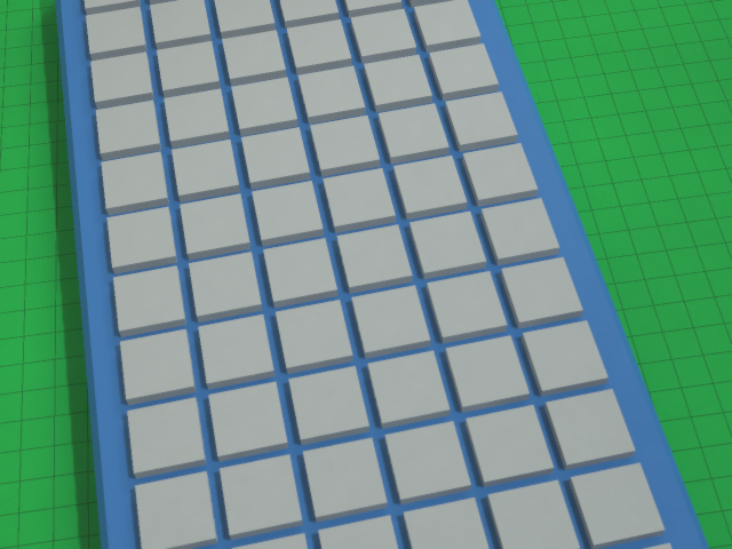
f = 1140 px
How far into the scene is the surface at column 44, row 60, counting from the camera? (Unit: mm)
352 millimetres.
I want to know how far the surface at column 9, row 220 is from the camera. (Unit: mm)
318 millimetres.
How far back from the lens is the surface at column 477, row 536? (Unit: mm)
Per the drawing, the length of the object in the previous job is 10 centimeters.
246 millimetres.
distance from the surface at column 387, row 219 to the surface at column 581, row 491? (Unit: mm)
87 millimetres.
